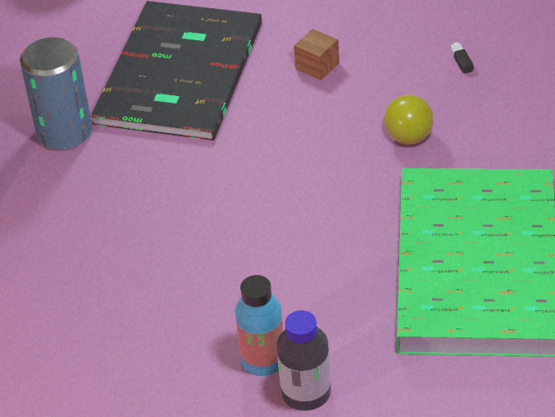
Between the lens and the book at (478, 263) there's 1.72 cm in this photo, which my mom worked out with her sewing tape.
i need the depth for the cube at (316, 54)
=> about 1.95 metres
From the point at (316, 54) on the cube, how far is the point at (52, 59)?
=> about 0.32 metres
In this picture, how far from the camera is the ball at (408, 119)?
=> about 1.85 metres
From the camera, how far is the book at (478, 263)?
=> About 1.72 metres, going by the photo. Is 1.72 cm a typo?
